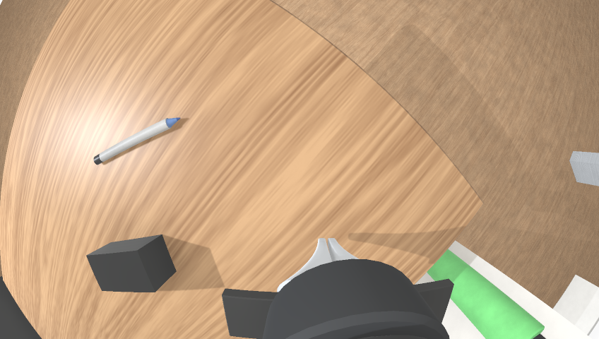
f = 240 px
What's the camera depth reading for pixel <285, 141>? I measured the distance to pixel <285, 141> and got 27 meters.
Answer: About 0.179 meters, going by the photo. Is 27 meters a typo?
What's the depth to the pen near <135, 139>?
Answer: approximately 0.174 meters
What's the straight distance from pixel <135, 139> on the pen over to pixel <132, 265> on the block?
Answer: approximately 0.105 meters
